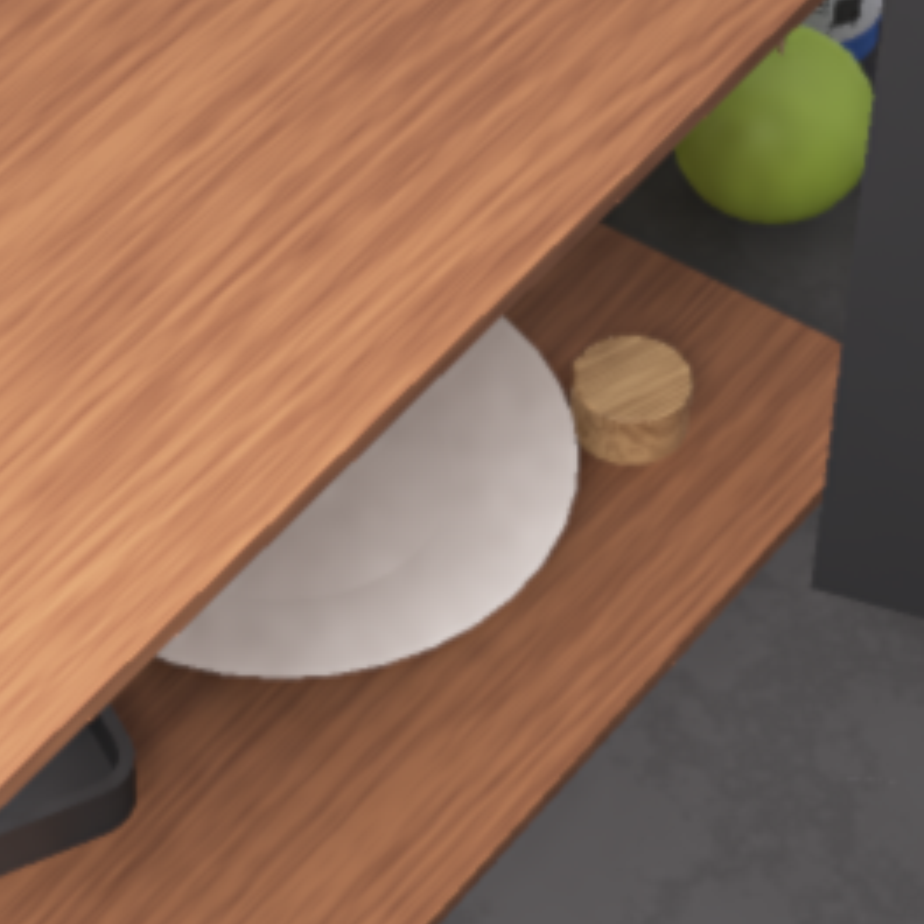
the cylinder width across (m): 0.04
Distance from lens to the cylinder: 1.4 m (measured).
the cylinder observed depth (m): 1.4
